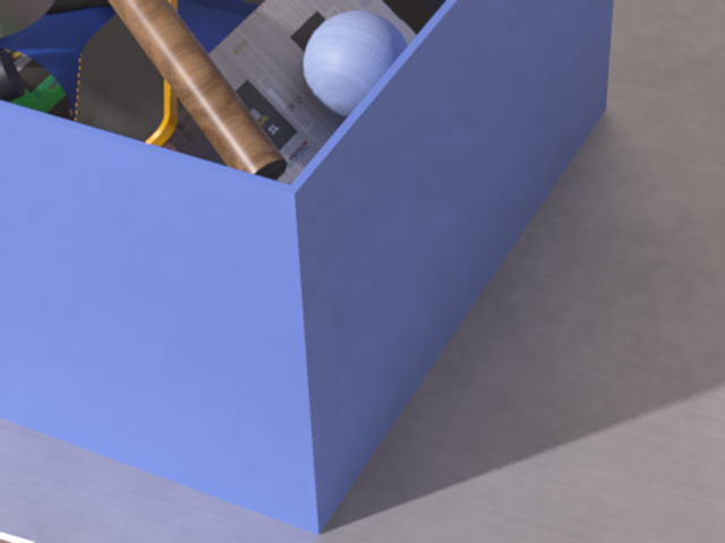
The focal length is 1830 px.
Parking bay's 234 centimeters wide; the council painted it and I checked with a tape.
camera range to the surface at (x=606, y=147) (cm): 116
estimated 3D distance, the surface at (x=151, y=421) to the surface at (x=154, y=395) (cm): 2
